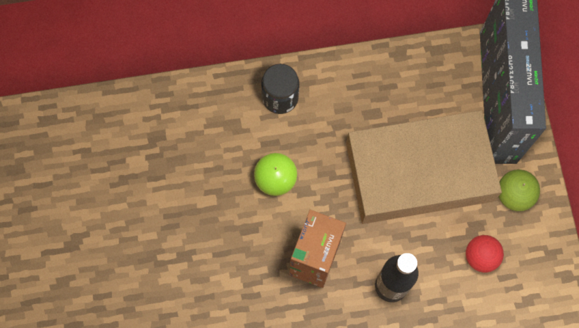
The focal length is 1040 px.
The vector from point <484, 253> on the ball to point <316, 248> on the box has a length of 31 centimeters.
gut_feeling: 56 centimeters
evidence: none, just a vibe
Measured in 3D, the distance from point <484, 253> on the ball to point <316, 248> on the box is 31 centimeters.
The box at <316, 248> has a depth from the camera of 171 centimeters.
